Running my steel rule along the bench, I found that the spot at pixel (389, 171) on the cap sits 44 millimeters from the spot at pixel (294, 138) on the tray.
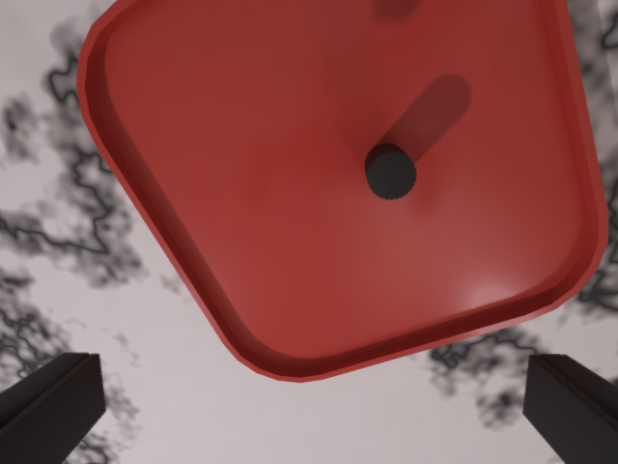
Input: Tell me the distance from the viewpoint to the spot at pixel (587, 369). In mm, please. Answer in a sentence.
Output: The range from the camera to the spot at pixel (587, 369) is 81 millimeters.
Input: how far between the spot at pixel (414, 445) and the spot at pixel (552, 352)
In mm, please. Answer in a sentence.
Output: A string stretched from the spot at pixel (414, 445) to the spot at pixel (552, 352) would measure 93 millimeters.
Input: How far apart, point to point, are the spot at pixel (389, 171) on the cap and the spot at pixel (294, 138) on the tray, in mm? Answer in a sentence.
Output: As the crow flies, the spot at pixel (389, 171) on the cap to the spot at pixel (294, 138) on the tray is 44 millimeters.
